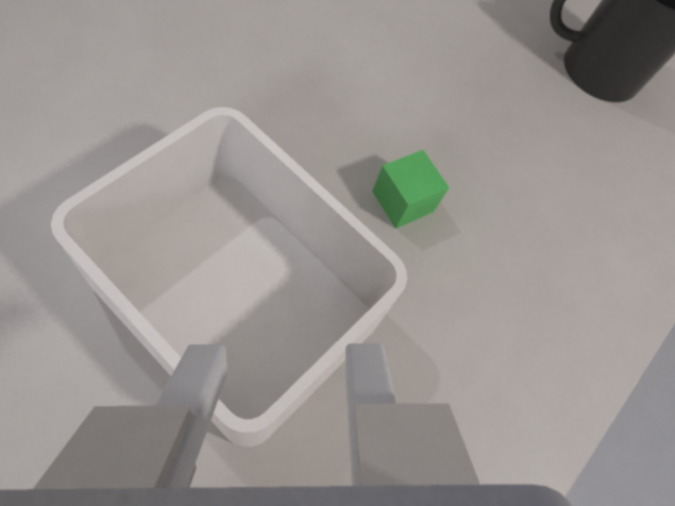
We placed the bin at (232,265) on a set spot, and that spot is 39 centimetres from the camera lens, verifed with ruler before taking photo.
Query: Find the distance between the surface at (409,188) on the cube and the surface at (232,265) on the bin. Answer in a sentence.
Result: It comes to 14.4 centimetres.
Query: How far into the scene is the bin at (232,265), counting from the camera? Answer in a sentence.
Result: The depth is 39 centimetres.
